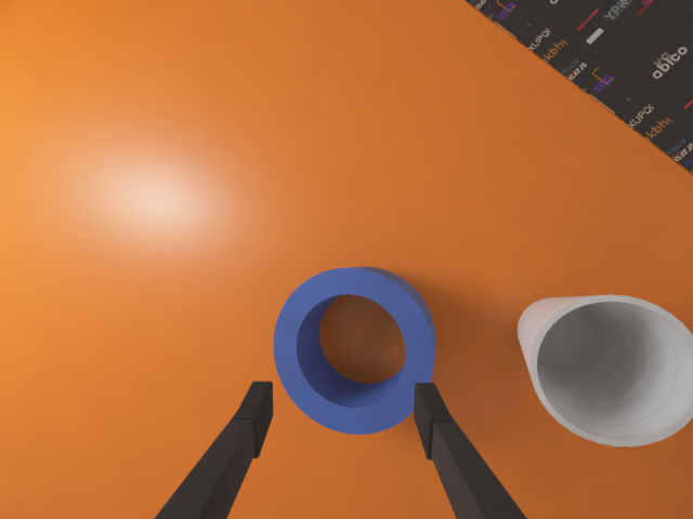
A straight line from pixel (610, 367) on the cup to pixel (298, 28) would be 33.8 centimetres long.
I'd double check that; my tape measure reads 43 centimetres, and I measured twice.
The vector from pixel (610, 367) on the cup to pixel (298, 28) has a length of 43 centimetres.
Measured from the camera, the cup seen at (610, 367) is 26.8 centimetres away.
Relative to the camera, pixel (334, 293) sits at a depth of 30.6 centimetres.
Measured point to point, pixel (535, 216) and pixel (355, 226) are 16.7 centimetres apart.
